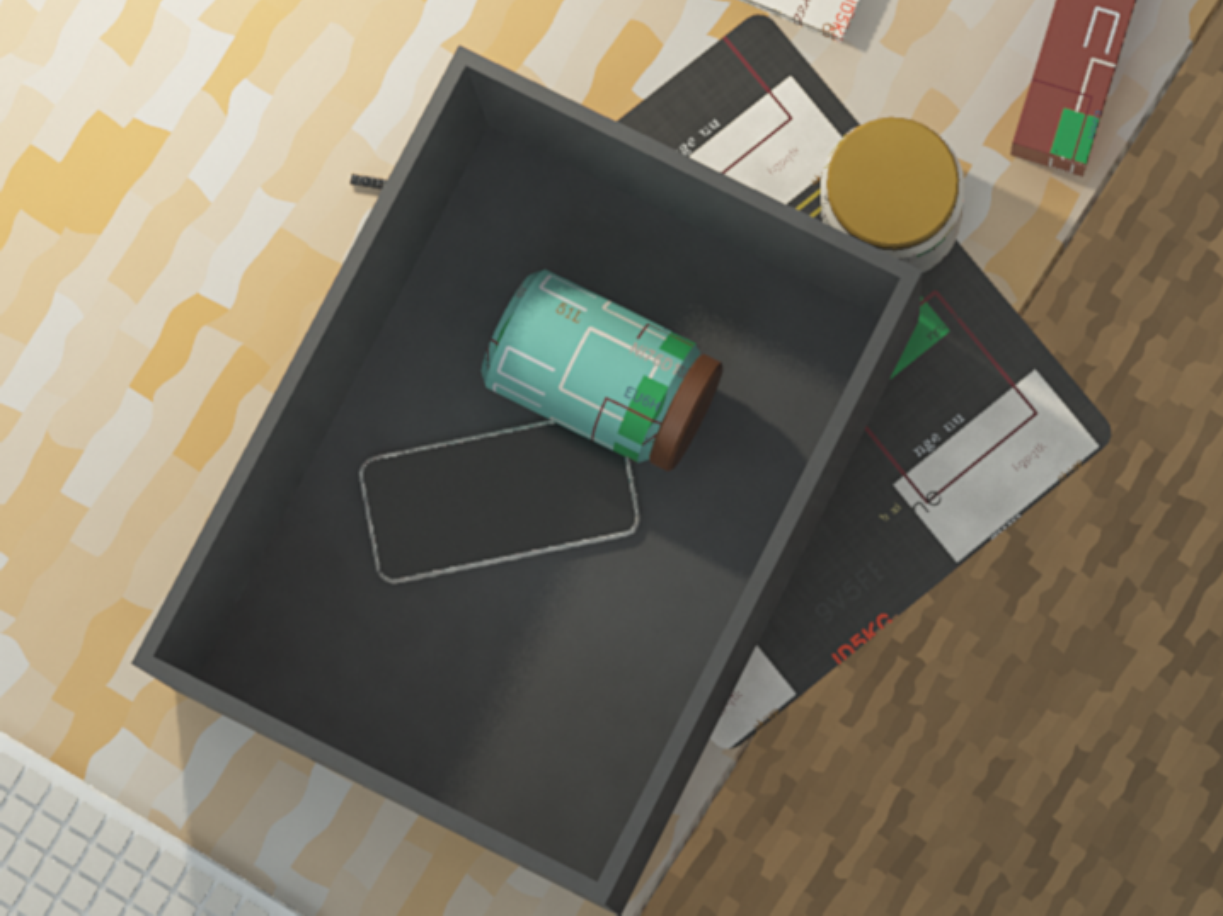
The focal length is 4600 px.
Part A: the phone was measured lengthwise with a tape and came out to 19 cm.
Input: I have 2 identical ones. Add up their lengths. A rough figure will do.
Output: 38 cm
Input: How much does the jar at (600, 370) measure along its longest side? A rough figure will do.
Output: 16 cm
